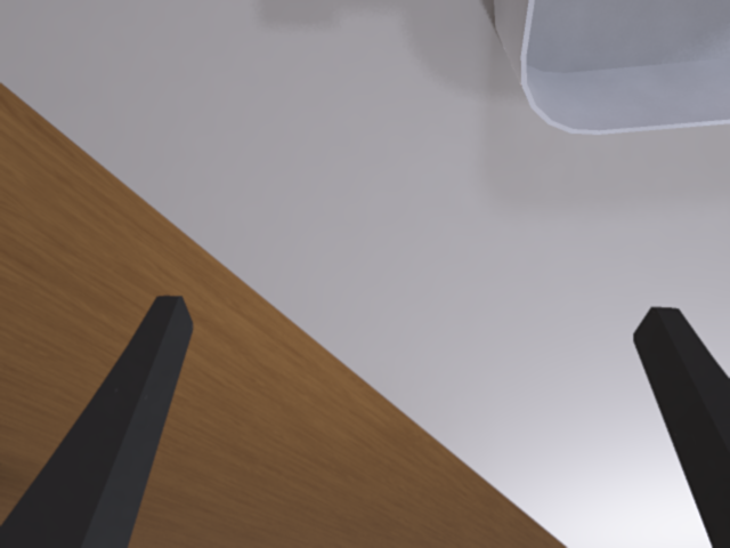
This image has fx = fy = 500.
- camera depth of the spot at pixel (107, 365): 1.872 m
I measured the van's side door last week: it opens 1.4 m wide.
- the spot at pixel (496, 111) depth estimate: 0.271 m
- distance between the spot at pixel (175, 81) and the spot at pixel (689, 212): 0.321 m
